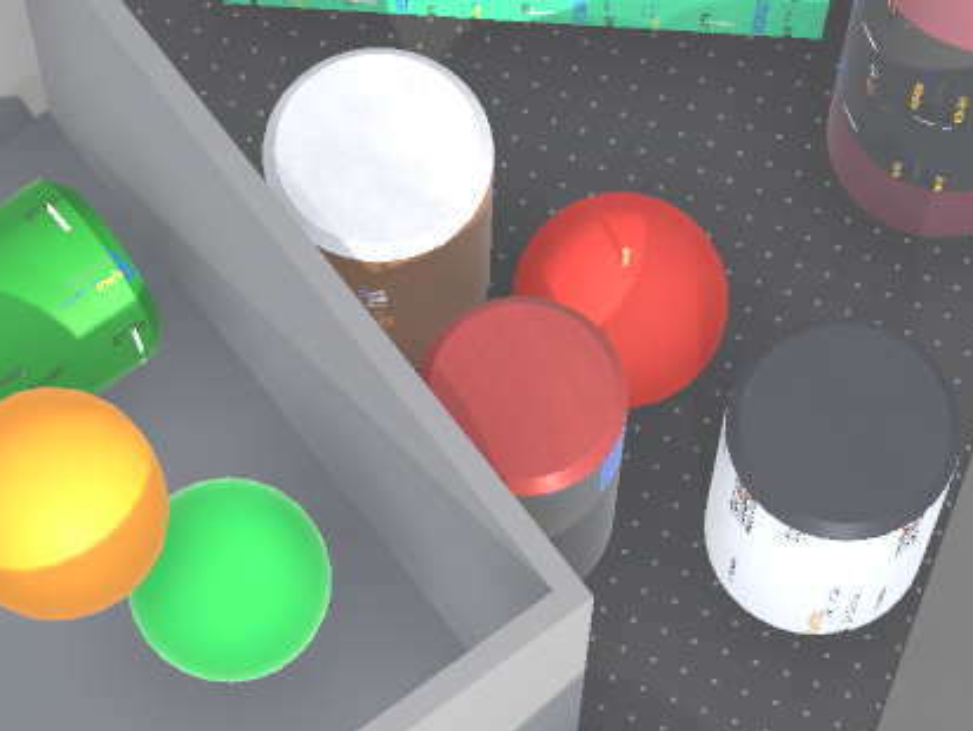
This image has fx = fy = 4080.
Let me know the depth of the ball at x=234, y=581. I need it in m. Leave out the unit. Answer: 1.3
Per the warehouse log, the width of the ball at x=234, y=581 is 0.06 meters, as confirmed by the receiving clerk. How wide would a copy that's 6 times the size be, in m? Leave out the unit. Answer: 0.36
